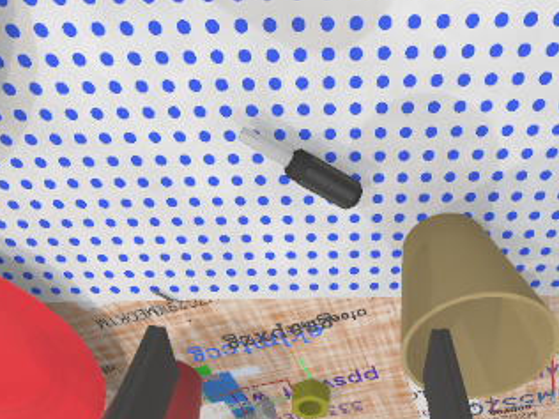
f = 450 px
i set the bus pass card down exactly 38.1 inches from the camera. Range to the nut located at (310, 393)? It's about 14.5 inches away.
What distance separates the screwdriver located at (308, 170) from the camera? It's roughly 10.1 inches from the lens.
